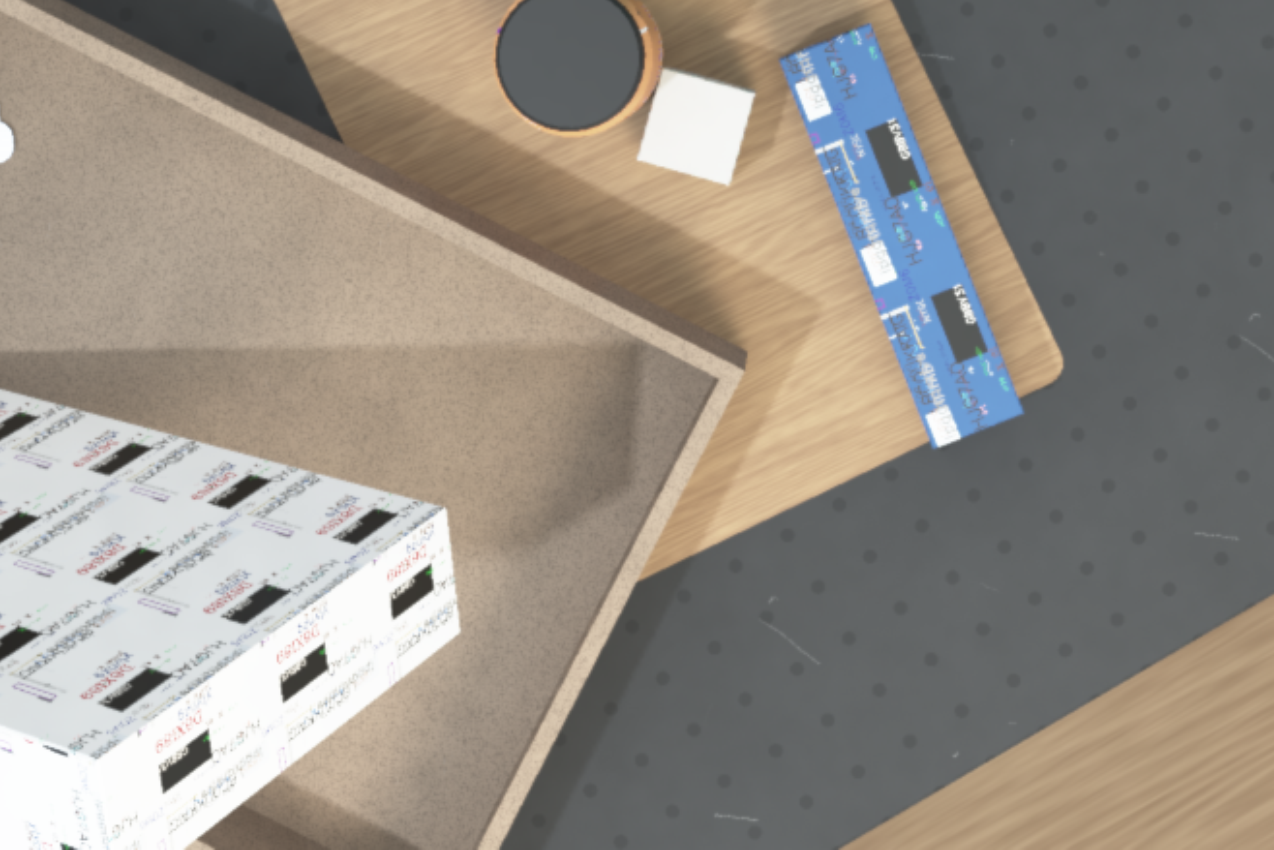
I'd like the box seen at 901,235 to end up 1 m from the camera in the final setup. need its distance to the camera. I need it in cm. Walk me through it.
Physical size ≈ 18.7 cm
Opposite edges: (825, 42), (978, 431)
Apparent size = √((978 - 825)² + (431 - 42)²) = 418 px
Focal length ≈ 3020 px
Distance from the camera = focal length × physical size / apparent size = 3020 × 18.7 / 418 = 135.1 cm
